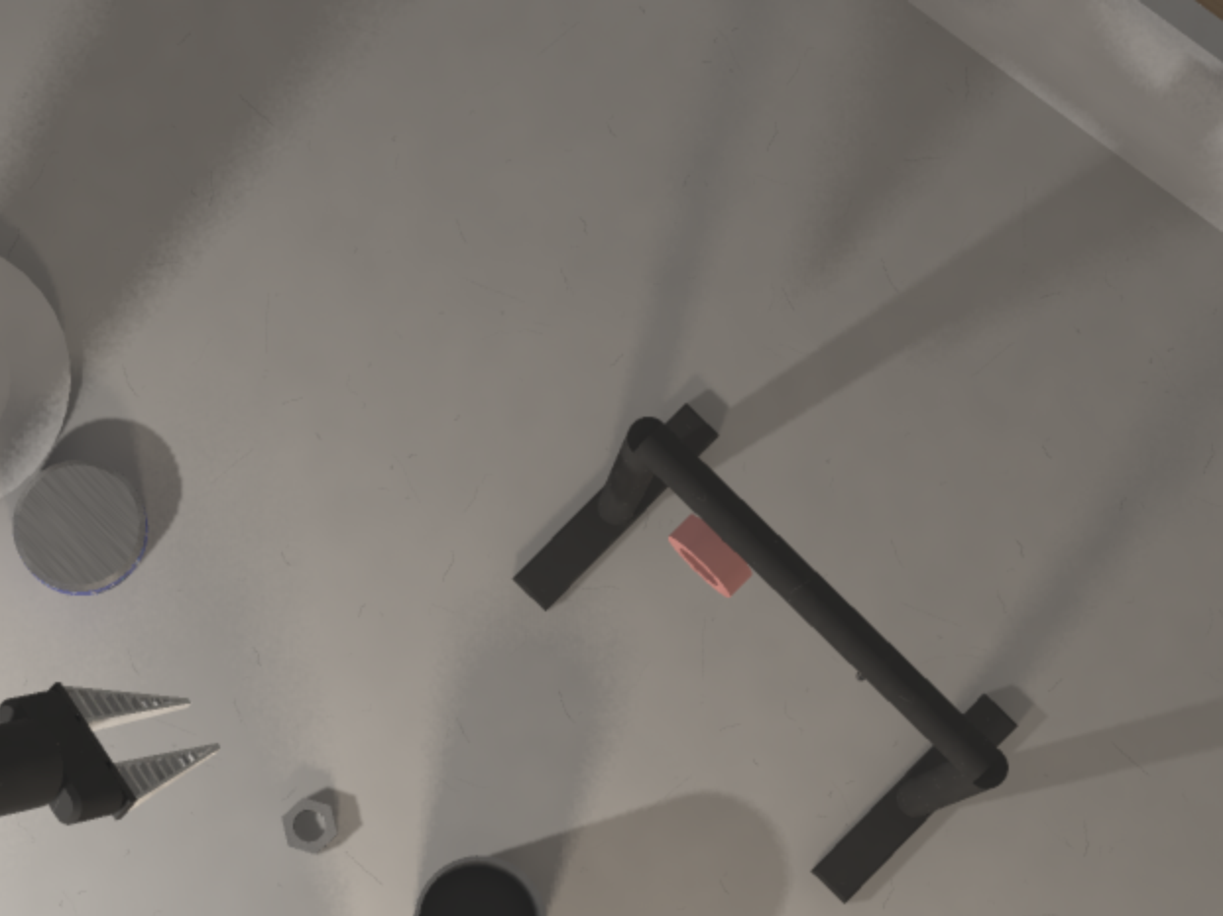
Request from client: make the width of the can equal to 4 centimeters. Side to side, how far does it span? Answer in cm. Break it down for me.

Distance from the camera ≈ 275.3 cm
Edge pixels: (32, 480), (127, 574)
Size in the image = √((127 - 32)² + (574 - 480)²) = 134 px
Focal length ≈ 4330 px
Actual size = distance from the camera · size in the image / focal length = 275.3 · 134 / 4330 = 8.5 cm
